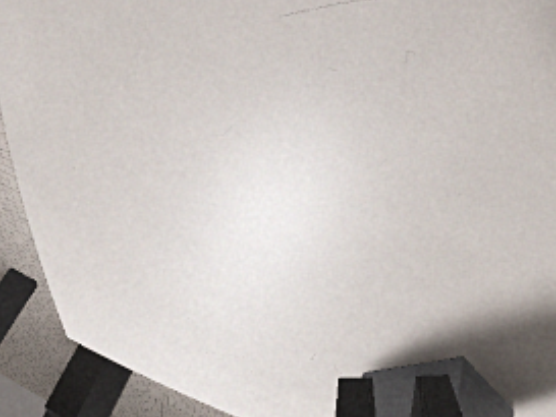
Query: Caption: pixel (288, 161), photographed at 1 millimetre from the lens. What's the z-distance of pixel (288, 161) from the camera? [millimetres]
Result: Roughly 154 millimetres. The 1 millimetre figure must have the wrong number or unit.
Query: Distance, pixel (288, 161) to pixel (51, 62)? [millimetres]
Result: Approx. 91 millimetres
